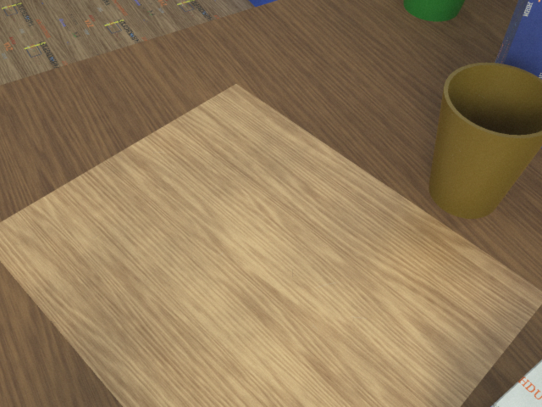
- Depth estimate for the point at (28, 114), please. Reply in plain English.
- The range from the camera to the point at (28, 114) is 52.3 cm.
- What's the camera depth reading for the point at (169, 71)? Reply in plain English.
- The camera sees the point at (169, 71) at a depth of 56.7 cm.
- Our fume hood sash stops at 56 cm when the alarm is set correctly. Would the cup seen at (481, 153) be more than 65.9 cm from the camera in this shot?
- no
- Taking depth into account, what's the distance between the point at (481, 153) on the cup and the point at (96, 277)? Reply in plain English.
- The distance from the point at (481, 153) on the cup to the point at (96, 277) is 28.1 cm.
